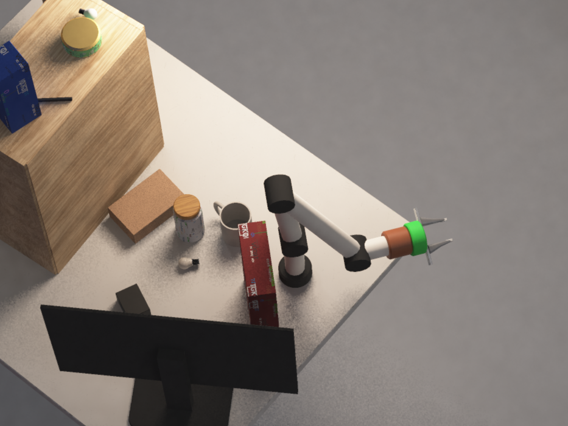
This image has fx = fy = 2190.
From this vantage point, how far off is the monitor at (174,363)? 461 cm.
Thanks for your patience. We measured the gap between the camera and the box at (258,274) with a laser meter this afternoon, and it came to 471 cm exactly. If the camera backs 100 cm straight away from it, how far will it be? 571 cm.
